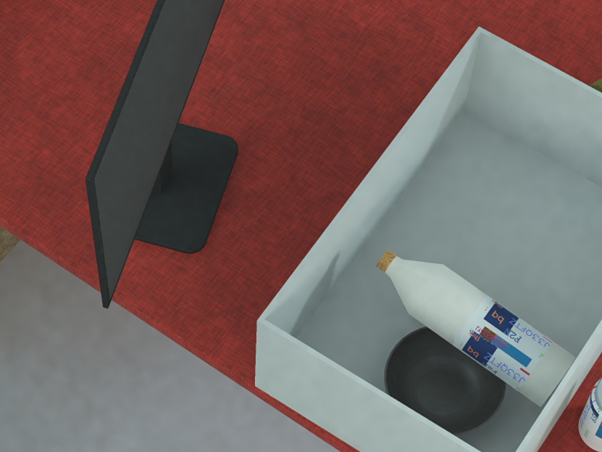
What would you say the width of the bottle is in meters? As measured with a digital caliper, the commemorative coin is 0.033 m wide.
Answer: 0.09 m.
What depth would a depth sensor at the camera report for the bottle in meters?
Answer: 2.54 m.
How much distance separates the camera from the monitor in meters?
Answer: 2.56 m.
